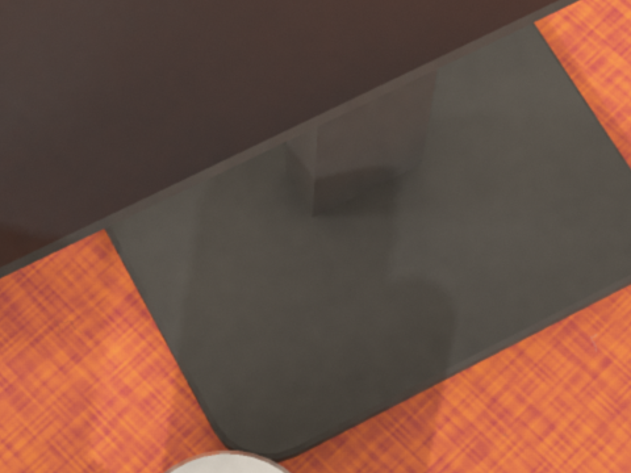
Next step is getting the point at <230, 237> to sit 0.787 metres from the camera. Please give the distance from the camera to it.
0.897 metres.
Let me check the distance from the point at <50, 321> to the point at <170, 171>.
0.161 metres.
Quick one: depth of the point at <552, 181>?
0.911 metres.
